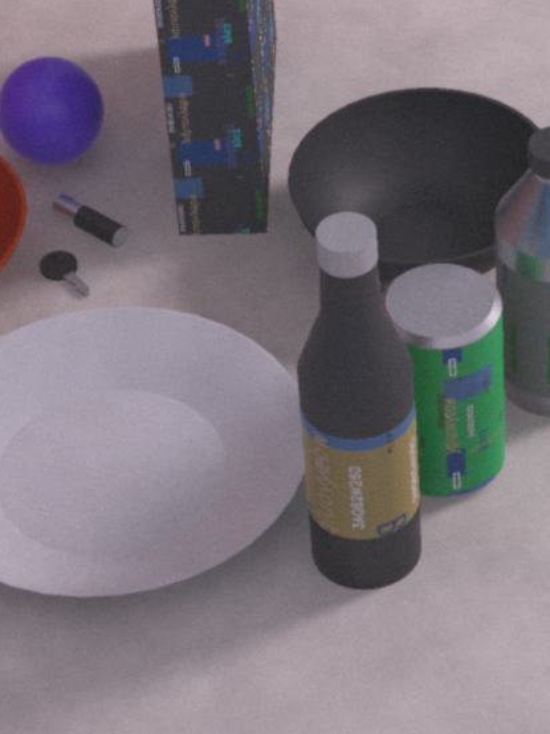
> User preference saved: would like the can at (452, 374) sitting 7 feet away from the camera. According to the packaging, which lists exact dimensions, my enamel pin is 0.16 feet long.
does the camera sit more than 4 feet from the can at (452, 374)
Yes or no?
yes
